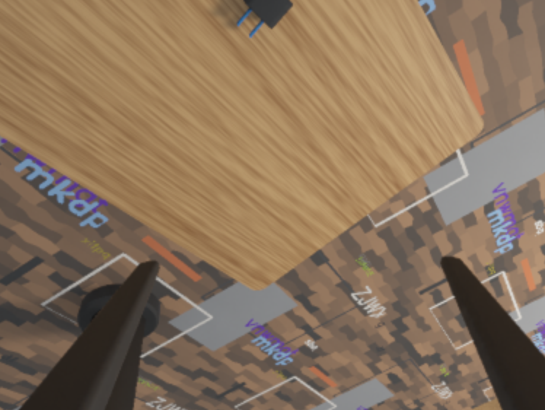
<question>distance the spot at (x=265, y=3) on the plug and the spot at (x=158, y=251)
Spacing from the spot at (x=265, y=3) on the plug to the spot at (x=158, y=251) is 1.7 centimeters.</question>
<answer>That 1.7 centimeters doesn't fit this picture. I'd estimate 28.6 centimeters.</answer>
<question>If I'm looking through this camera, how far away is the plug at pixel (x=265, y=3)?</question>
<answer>About 30.5 centimeters.</answer>
